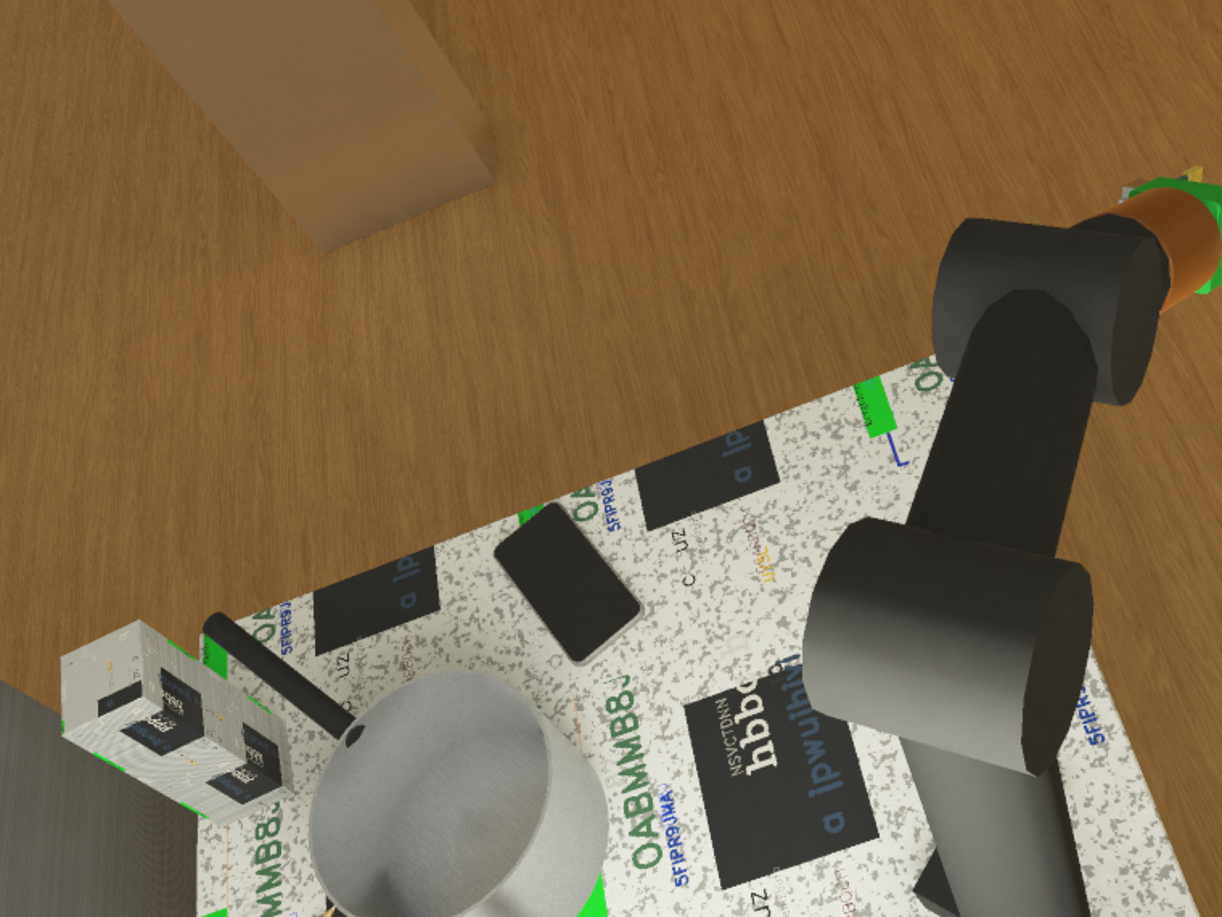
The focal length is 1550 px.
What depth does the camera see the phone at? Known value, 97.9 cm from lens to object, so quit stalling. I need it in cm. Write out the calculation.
Distance = 97.9 cm, as given
No estimate is needed, so the answer is 97.9 cm.
